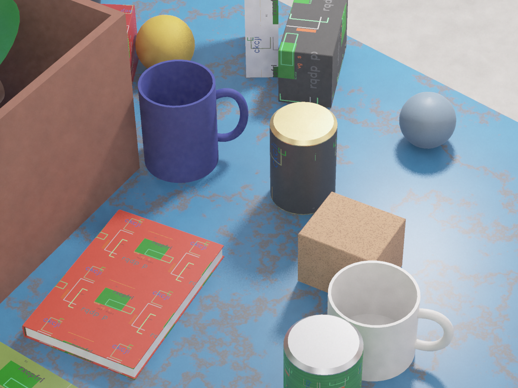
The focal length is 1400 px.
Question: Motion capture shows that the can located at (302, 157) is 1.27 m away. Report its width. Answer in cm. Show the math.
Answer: Distance from the camera ~ 127.0 cm (given)
Edge pixels: (270, 158), (336, 158)
Size in pixels = 336 - 270 = 66 px
Real size = distance from the camera * size in pixels / focal length = 127.0 * 66 / 1400 = 6.0 cm
